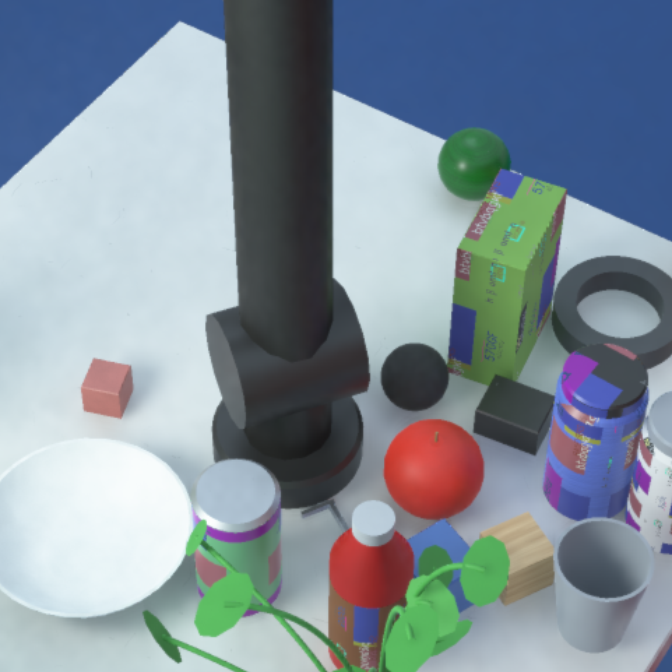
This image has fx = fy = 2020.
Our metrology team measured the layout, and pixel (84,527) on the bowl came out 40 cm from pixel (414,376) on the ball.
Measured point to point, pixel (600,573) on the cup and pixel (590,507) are 9 cm apart.
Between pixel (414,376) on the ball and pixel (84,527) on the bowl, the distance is 40 cm.
